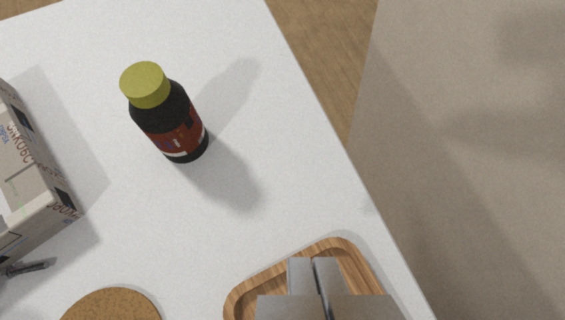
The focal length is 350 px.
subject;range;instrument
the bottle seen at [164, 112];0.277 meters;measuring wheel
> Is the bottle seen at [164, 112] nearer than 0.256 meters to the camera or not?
No.
